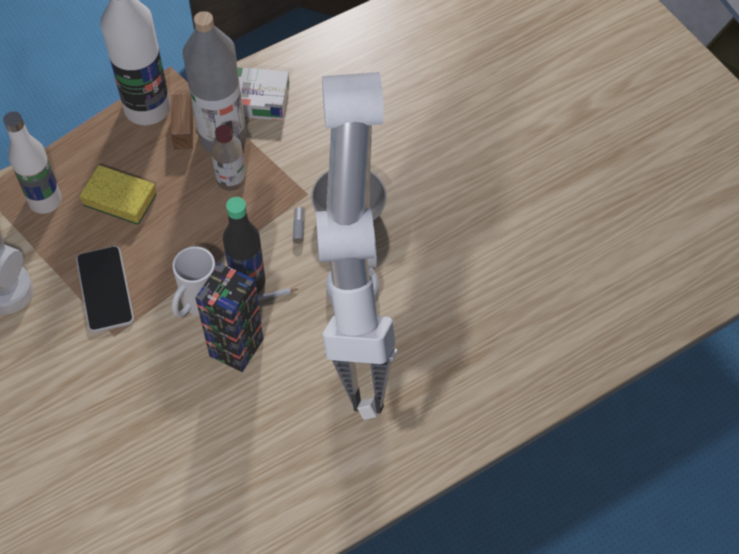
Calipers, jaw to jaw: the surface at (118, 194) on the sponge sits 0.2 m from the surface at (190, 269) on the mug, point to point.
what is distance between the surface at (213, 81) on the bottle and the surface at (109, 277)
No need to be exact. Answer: approx. 0.4 m
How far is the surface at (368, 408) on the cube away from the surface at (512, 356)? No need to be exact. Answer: approx. 0.3 m
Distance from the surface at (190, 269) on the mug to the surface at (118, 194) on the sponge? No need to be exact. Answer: 0.2 m
